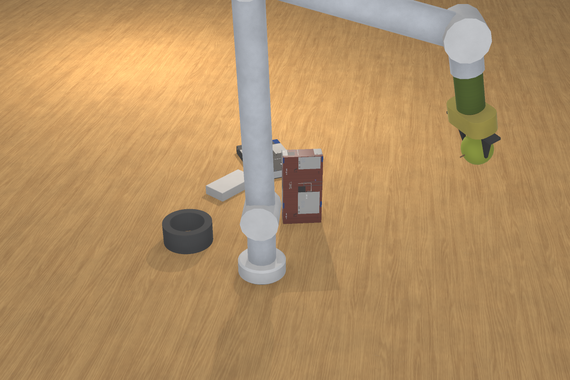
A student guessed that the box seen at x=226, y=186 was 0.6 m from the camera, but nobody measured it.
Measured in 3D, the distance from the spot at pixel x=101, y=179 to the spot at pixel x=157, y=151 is 0.2 m.
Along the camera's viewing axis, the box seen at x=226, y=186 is 1.8 m out.
